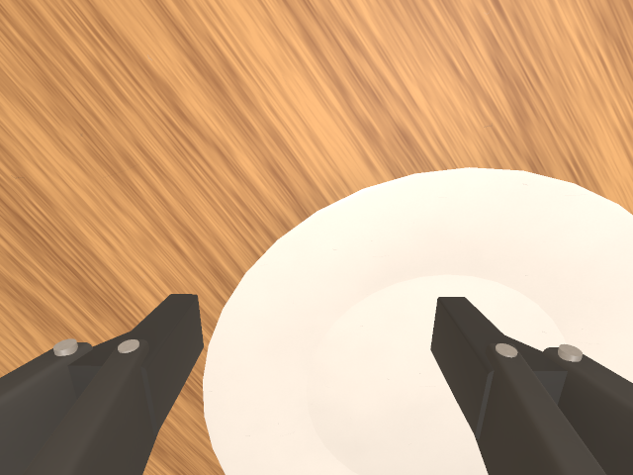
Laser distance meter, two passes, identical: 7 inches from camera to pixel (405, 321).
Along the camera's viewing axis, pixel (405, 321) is 7 inches out.
